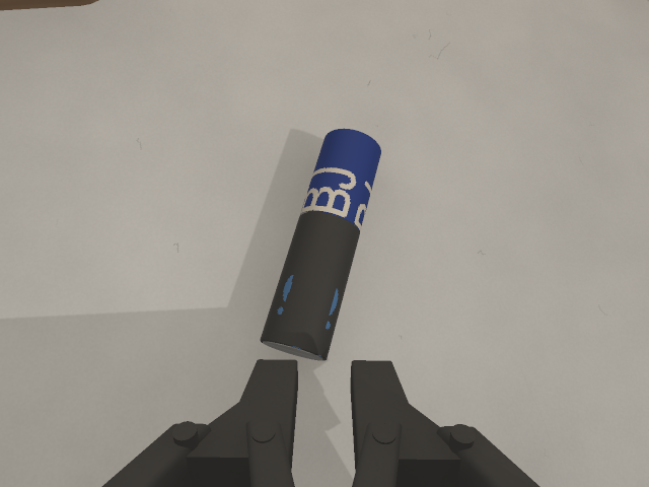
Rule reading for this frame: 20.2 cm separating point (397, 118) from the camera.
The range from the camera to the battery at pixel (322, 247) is 15.3 cm.
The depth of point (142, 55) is 19.2 cm.
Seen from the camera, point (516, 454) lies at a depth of 16.5 cm.
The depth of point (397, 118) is 20.2 cm.
